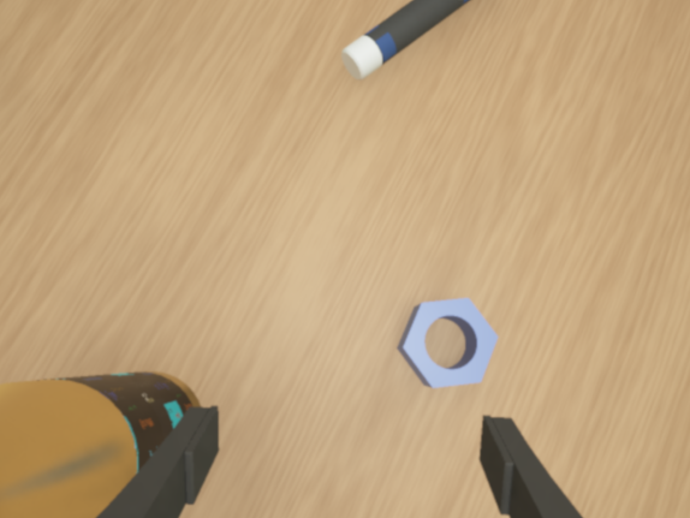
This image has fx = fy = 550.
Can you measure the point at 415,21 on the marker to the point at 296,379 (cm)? Just about 19 cm.
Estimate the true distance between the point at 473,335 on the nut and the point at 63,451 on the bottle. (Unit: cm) I get 17.7 cm.
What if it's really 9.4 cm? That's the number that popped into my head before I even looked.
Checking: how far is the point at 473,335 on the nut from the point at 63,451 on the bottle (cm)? It comes to 17.7 cm.
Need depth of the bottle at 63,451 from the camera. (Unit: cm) That's 13.2 cm.
